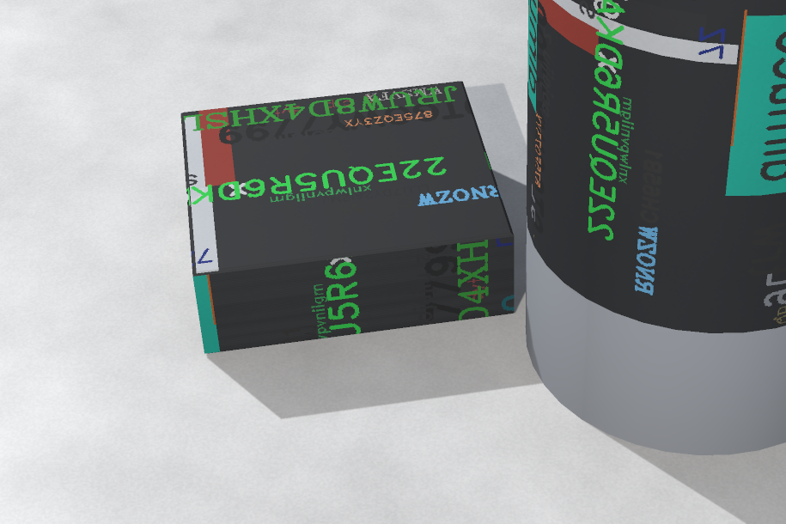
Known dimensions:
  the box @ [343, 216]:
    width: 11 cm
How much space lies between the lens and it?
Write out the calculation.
Physical size: about 11.0 cm (your figure)
Opposite edges: (190, 233), (499, 193)
Size in pixels = sqrt((499 - 190)^2 + (233 - 193)^2) = 312 px
Focal length: about 1620 px
Depth = focal length * physical size / size in pixels = 1620 * 11.0 / 312 = 57.1 cm
